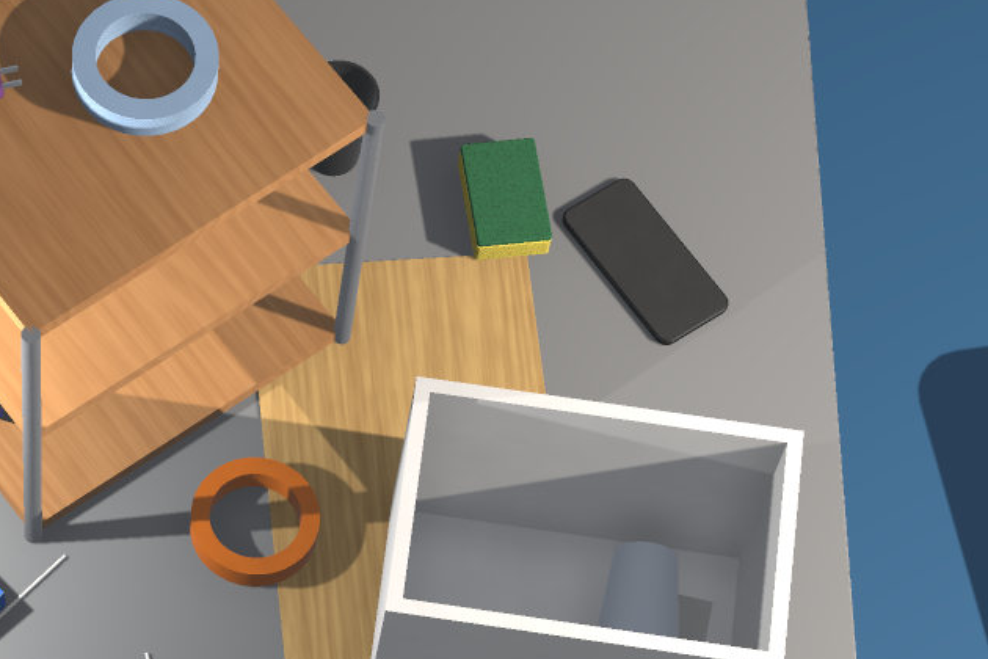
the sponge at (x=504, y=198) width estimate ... 0.07 metres
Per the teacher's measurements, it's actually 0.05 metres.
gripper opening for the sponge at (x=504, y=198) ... 0.05 metres
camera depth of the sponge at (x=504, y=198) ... 2.33 metres
